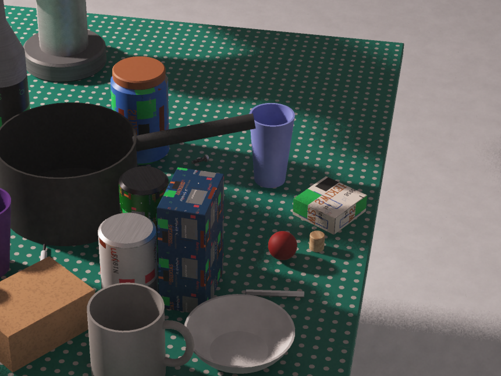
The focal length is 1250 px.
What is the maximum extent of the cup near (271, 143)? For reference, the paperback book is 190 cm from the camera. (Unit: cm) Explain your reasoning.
Depth ≈ 183.7 cm
Edge pixels: (272, 103), (272, 187)
Apparent span = 187 - 103 = 84 px
Physical span = depth · apparent span / focal length = 183.7 · 84 / 1250 = 12.3 cm
